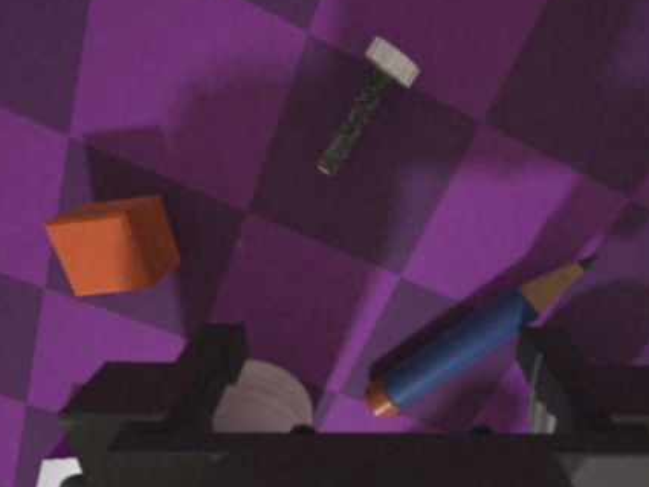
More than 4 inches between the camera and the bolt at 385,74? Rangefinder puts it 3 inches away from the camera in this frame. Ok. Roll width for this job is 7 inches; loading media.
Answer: No
